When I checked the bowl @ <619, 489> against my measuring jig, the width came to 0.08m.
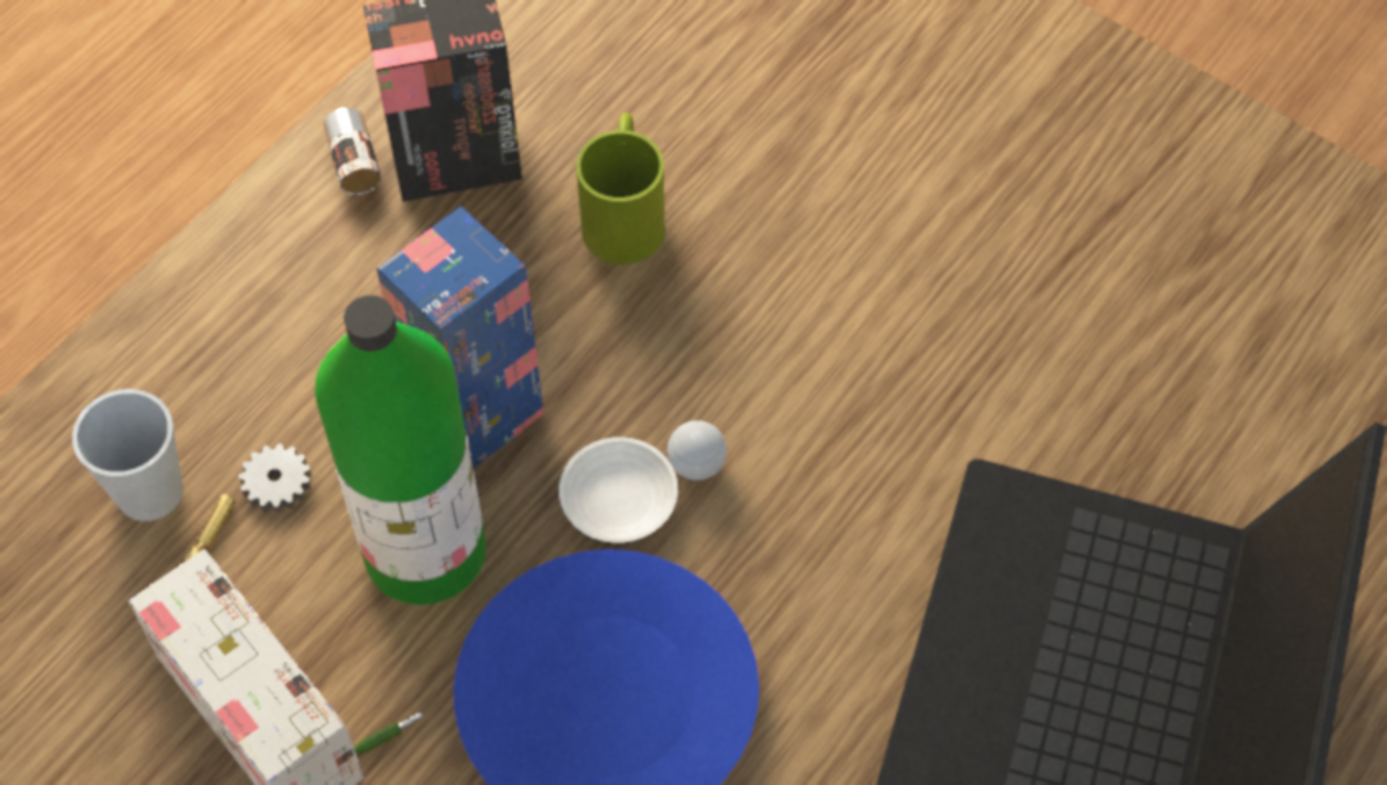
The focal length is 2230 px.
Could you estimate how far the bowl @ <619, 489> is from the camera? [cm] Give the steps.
Actual size = 8.0 cm (from the question)
Edges: (560, 489), (676, 489)
Size in the image = 676 − 560 = 116 px
Depth = focal length × actual size ÷ size in the image = 2230 × 8.0 ÷ 116 = 153.8 cm
